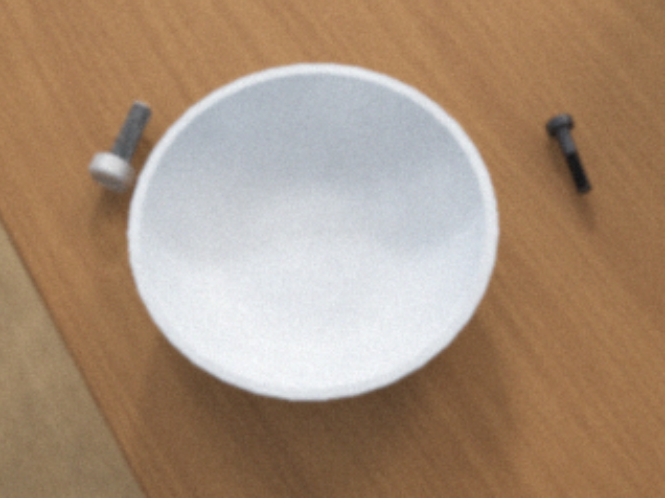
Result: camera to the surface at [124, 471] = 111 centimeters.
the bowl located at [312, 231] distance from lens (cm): 26
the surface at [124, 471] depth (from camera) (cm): 111
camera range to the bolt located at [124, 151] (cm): 26
